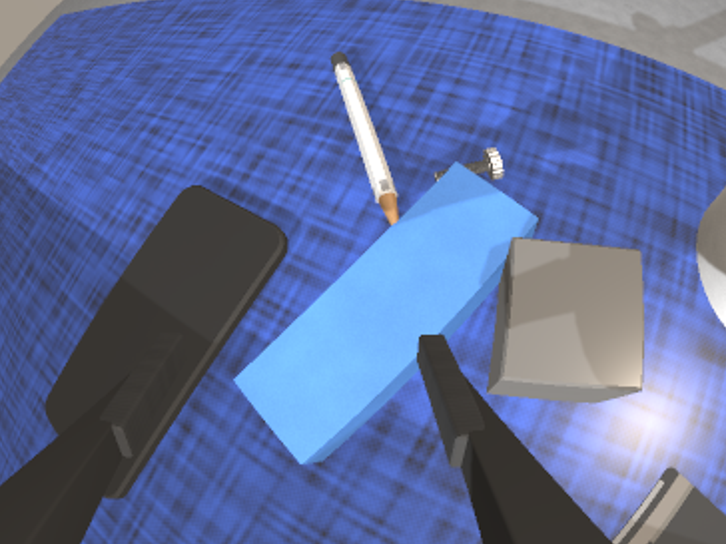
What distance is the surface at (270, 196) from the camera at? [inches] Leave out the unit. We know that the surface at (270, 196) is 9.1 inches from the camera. 9.1
